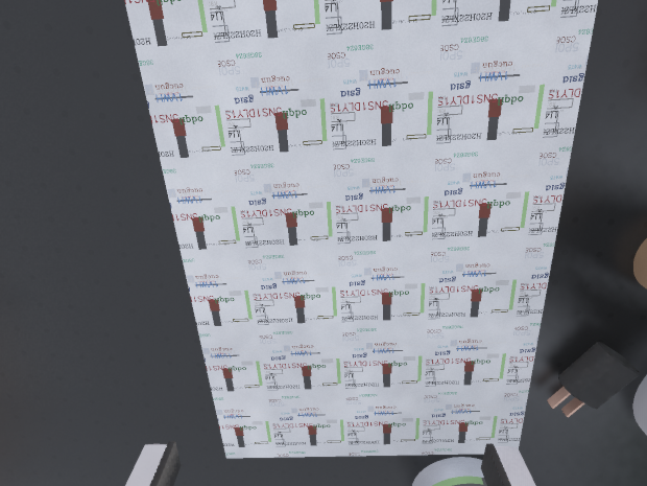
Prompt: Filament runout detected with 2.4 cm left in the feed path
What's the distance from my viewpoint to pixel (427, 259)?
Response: 22.7 cm.

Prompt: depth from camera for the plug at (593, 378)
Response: 23.4 cm.

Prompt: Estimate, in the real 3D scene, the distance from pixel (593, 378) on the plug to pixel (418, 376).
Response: 10 cm.

